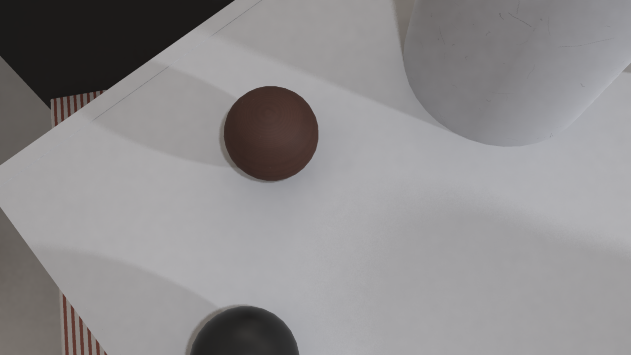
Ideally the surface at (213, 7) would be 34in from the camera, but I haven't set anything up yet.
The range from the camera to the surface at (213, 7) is 25.8in.
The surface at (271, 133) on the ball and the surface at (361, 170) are 2.1in apart.
